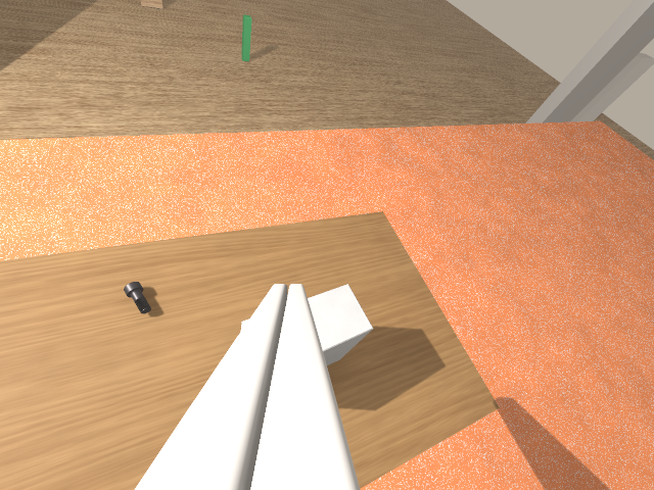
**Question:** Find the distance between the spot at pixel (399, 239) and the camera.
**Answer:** 46 cm.

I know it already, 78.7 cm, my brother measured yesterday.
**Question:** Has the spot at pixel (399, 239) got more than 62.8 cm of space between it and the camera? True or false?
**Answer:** True.

